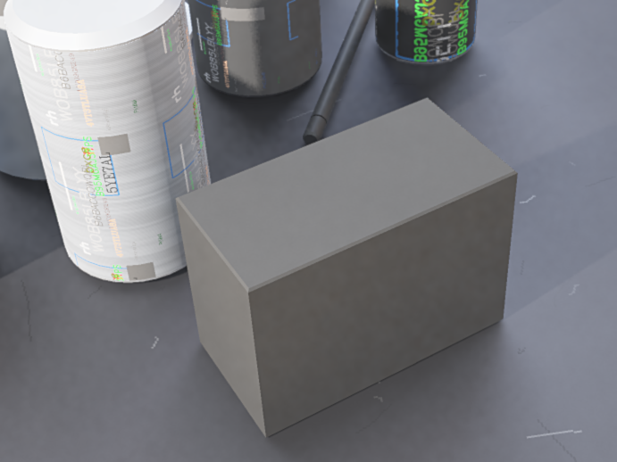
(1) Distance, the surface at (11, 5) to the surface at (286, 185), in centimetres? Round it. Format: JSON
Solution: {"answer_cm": 12}
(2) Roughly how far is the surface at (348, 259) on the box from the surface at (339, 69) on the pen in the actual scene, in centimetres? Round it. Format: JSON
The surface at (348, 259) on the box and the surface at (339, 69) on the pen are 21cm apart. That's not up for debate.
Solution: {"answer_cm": 21}
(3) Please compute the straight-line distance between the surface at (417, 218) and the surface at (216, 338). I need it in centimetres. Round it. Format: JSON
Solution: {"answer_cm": 9}
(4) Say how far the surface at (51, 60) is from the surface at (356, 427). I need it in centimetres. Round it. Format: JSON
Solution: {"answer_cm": 17}
